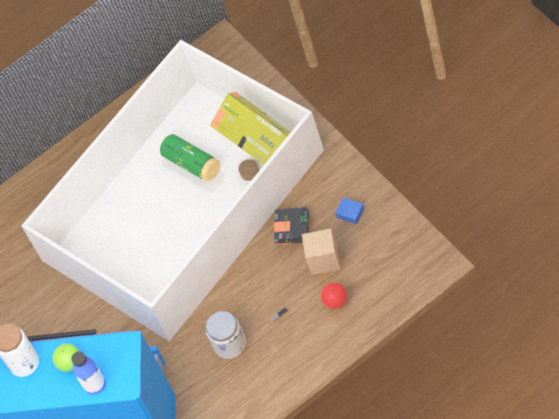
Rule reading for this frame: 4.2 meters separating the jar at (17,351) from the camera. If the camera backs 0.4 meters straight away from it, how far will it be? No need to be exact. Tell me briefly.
That would be 4.6 meters.
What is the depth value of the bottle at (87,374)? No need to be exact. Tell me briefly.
The camera is separated from the bottle at (87,374) by 4.2 meters.
